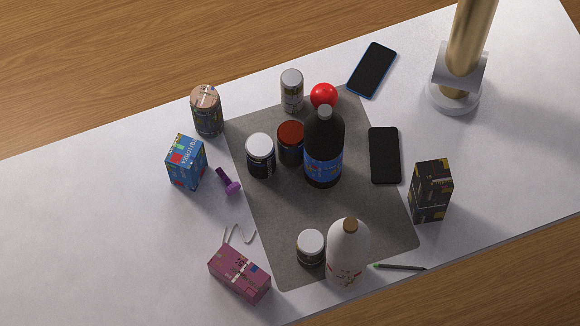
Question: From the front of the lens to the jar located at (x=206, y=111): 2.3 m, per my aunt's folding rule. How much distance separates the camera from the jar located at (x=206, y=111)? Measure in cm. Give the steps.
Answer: Distance = 230.0 cm (from the question)
There's nothing to calculate: the depth is 230.0 cm.
